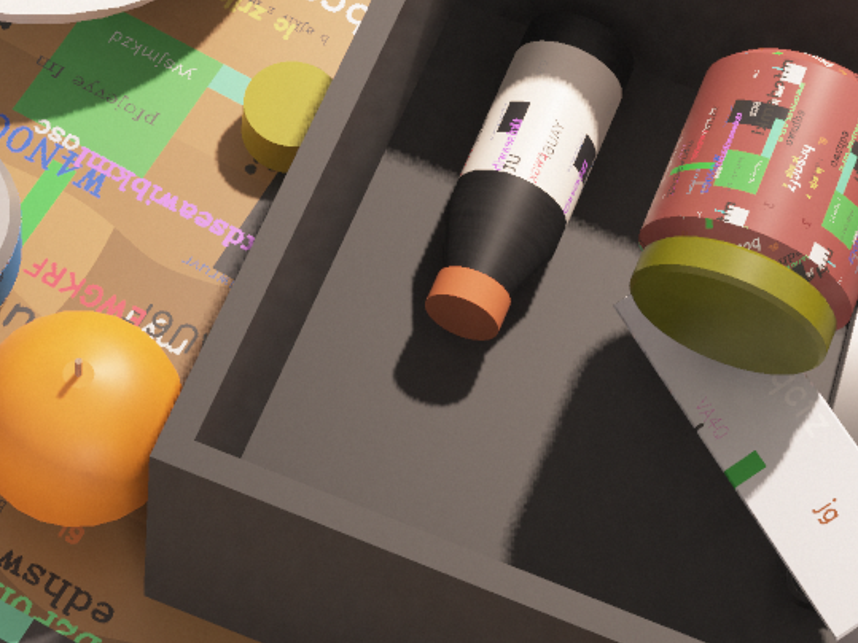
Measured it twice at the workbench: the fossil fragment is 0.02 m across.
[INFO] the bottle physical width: 0.05 m
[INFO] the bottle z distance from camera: 1.33 m
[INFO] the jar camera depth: 1.23 m
